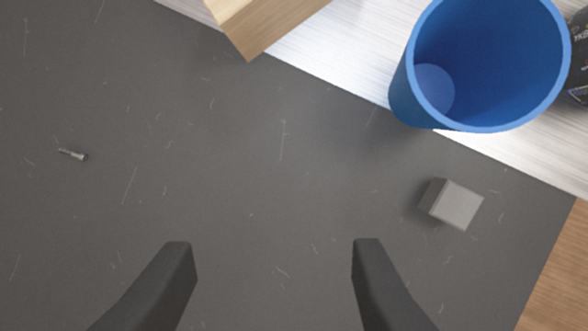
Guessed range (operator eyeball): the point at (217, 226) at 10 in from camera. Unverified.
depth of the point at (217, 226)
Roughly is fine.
9 in
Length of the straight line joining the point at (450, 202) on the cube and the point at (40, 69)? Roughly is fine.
13 in
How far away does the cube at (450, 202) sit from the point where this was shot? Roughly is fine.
7 in
